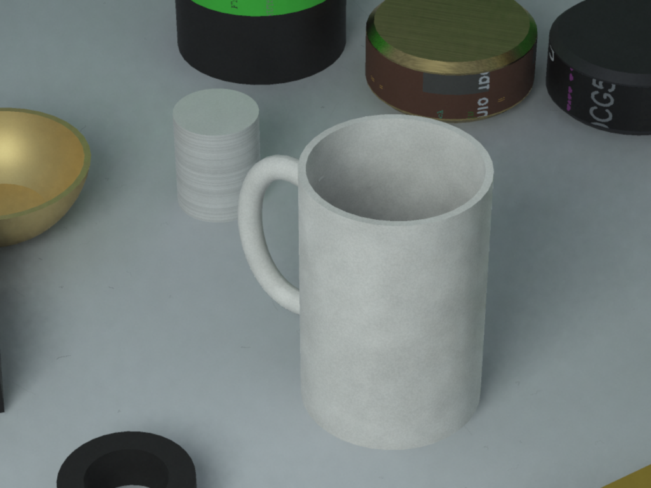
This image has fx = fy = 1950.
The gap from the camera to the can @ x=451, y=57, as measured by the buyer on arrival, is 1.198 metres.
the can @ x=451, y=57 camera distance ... 1.198 metres
